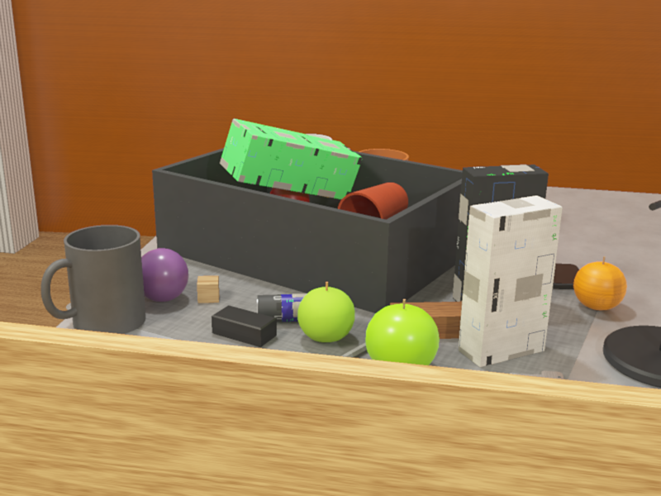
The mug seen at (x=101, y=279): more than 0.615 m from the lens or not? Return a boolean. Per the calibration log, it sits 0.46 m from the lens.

False

